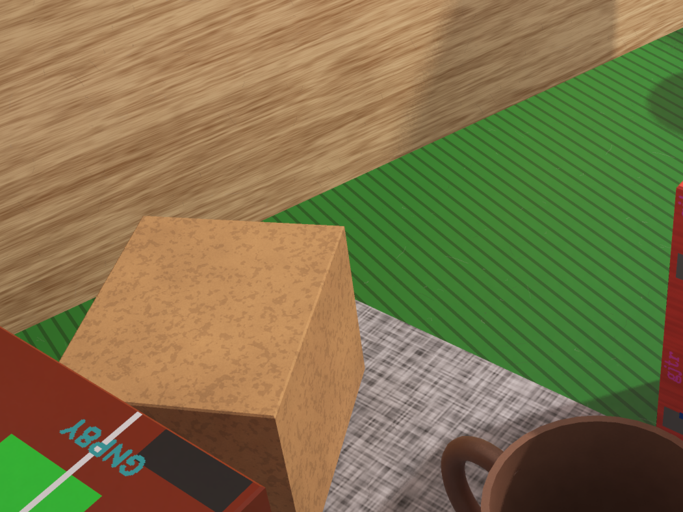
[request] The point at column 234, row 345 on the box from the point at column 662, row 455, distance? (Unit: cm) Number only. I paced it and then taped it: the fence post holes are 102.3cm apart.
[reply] 17.7
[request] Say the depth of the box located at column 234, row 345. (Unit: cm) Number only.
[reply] 48
